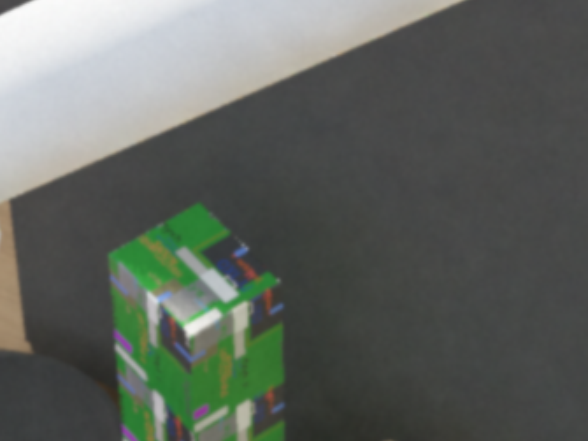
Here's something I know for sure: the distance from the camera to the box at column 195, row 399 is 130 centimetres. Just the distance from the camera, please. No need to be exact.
130 centimetres

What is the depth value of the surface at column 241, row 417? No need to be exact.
133 centimetres

